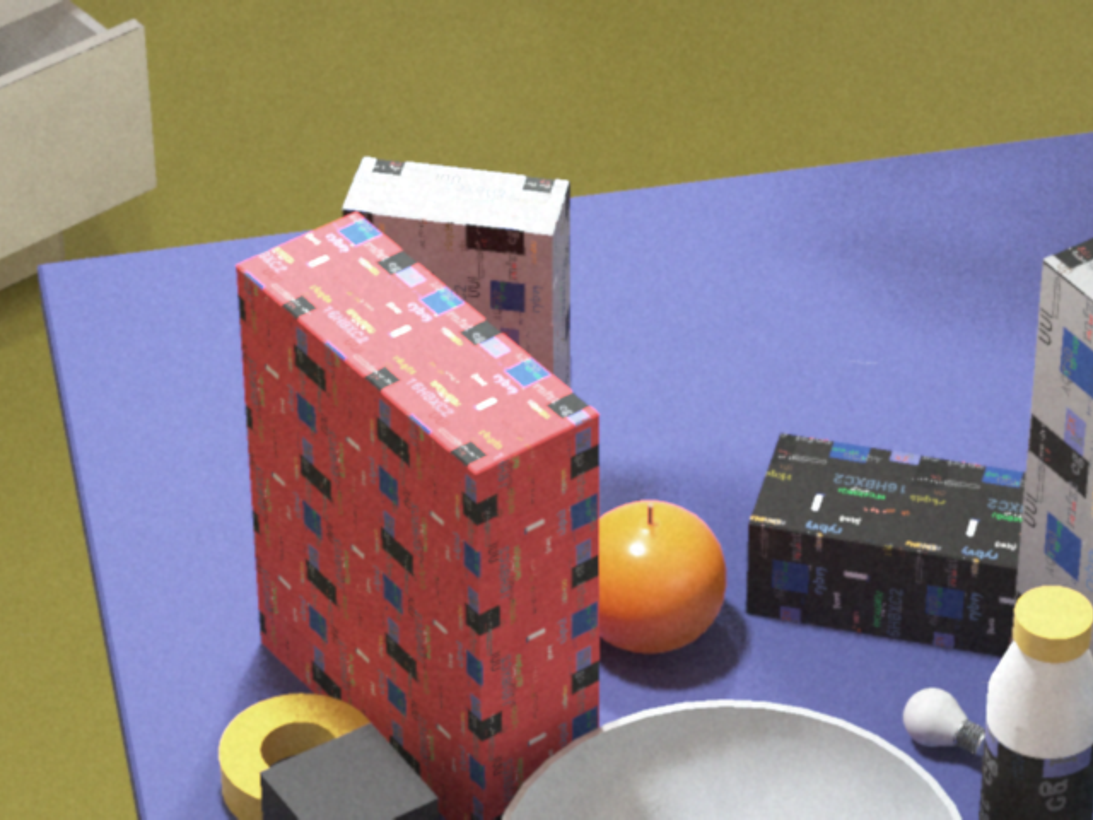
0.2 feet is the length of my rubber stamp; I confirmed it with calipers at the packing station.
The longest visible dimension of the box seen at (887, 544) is 0.4 feet.
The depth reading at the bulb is 5.9 feet.
